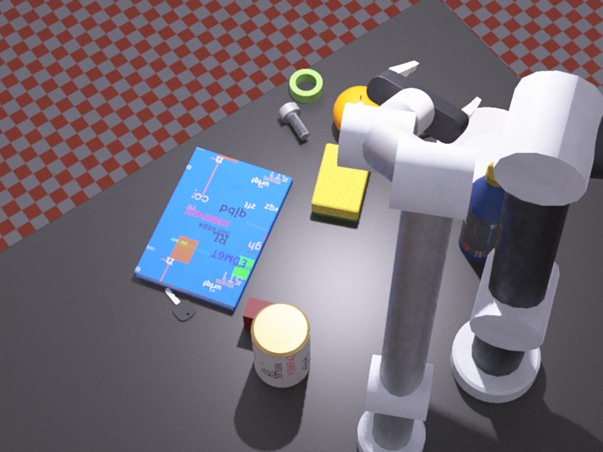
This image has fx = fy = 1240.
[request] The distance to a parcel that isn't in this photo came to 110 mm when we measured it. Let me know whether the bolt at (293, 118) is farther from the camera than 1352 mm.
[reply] Yes
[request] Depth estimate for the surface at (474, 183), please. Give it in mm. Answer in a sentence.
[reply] Measured from the camera, the surface at (474, 183) is 1597 mm away.
